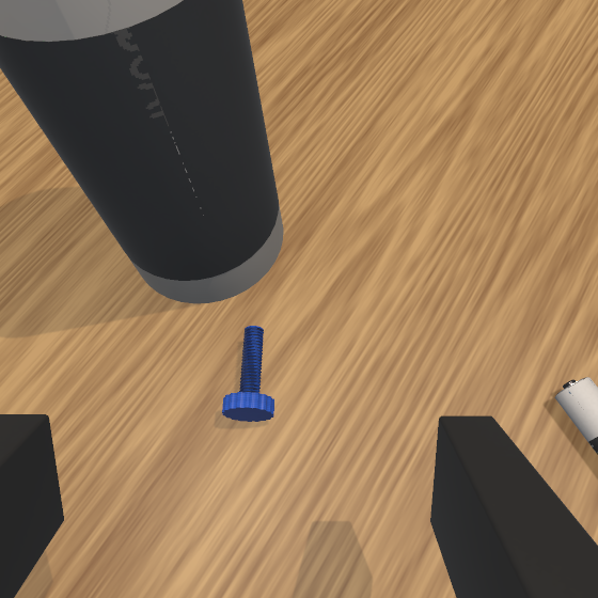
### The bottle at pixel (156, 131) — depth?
10.7 centimeters

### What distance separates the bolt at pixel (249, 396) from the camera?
14 centimeters

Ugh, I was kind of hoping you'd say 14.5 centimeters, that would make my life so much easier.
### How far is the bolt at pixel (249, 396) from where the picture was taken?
14 centimeters

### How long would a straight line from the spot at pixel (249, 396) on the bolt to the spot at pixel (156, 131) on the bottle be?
7 centimeters

